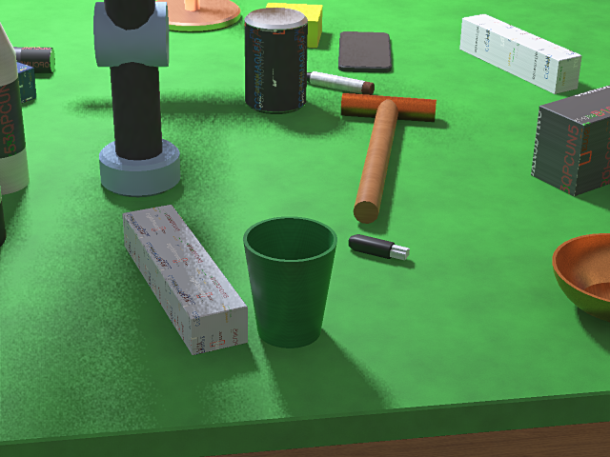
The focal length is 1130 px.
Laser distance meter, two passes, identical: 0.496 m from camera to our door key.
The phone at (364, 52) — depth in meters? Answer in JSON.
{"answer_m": 1.517}
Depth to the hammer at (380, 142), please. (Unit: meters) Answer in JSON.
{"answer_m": 1.215}
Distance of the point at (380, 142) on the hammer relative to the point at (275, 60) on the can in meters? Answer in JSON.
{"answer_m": 0.18}
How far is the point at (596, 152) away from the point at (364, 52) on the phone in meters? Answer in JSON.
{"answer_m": 0.45}
